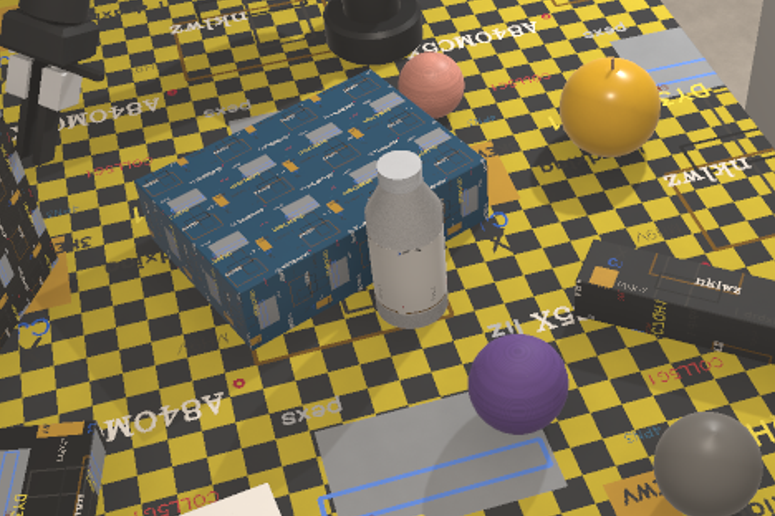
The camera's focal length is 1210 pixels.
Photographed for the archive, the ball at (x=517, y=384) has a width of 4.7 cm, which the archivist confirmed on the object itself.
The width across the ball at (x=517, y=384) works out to 4.7 cm.
